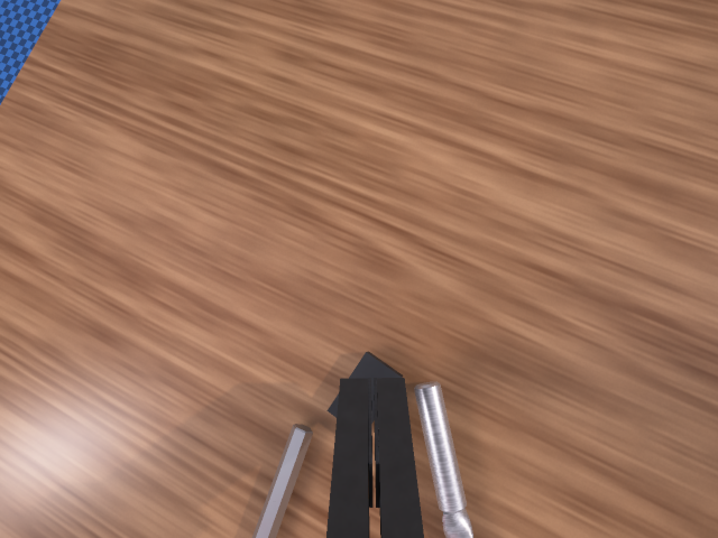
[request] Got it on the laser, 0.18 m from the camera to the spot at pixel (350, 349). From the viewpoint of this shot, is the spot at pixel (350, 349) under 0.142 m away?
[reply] no
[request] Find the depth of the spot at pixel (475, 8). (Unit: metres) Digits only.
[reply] 0.199
